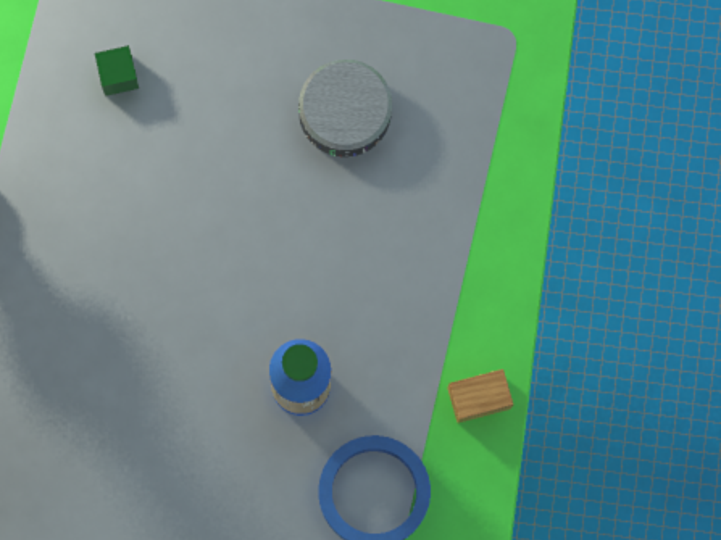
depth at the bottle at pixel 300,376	1.78 m
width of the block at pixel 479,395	0.04 m
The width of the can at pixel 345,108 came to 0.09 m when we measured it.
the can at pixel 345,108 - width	0.09 m
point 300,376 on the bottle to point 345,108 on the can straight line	0.31 m
